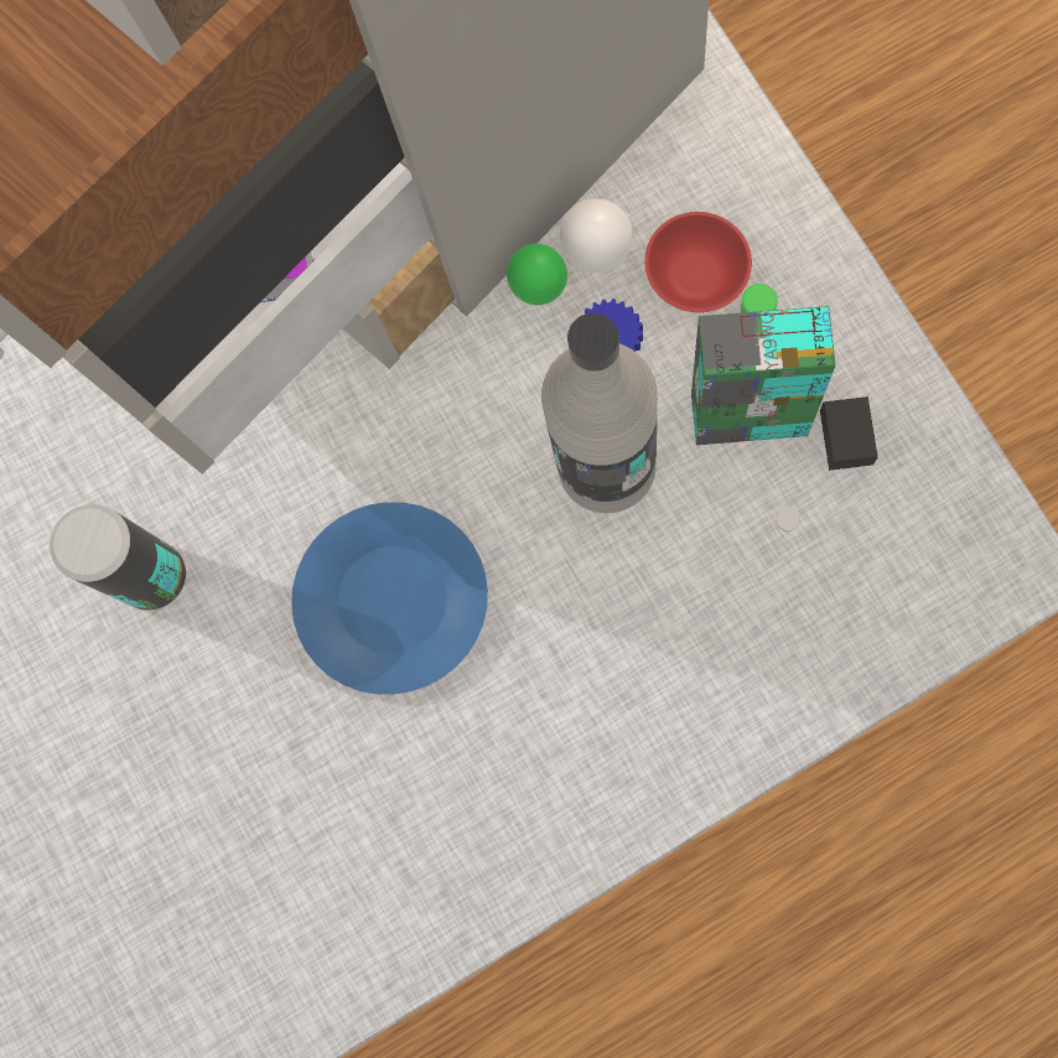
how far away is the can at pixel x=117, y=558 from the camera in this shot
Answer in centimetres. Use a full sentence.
The distance from the camera to the can at pixel x=117, y=558 is 100.1 cm.
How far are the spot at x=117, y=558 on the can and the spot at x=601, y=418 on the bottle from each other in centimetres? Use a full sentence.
The distance from the spot at x=117, y=558 on the can to the spot at x=601, y=418 on the bottle is 34.4 cm.
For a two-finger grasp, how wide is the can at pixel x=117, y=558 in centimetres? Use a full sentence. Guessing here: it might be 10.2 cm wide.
The width across the can at pixel x=117, y=558 works out to 5 cm.
